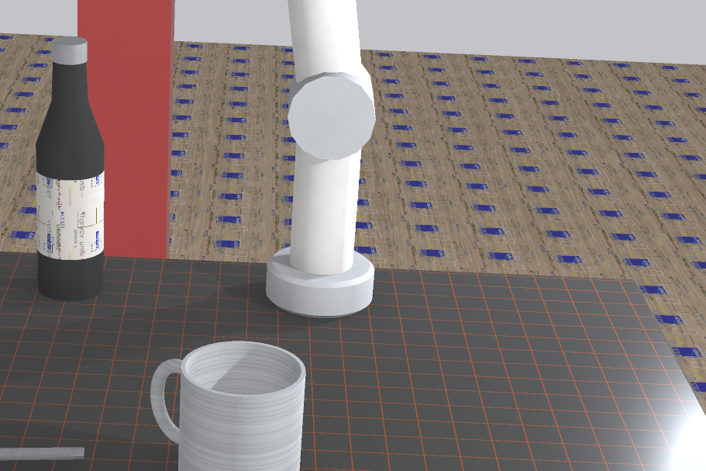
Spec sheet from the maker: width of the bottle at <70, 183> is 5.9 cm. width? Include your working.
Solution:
Physical size = 5.9 cm (from the question)
Answer: 5.9 cm
